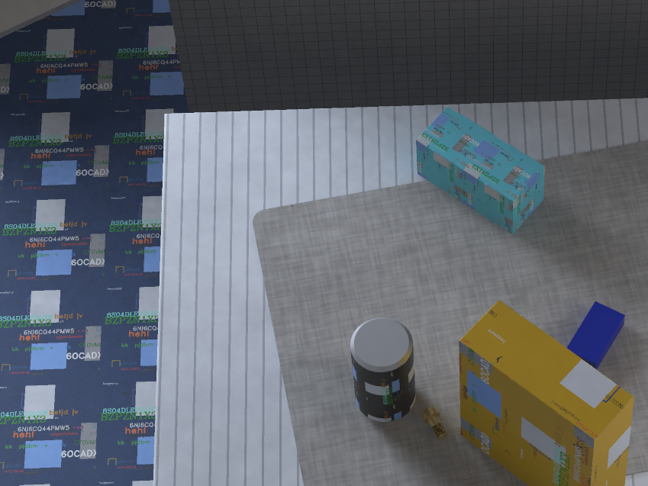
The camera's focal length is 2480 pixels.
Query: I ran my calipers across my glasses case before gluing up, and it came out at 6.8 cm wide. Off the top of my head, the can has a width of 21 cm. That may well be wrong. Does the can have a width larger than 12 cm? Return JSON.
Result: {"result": false}
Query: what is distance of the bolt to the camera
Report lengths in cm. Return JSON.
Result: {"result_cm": 268}
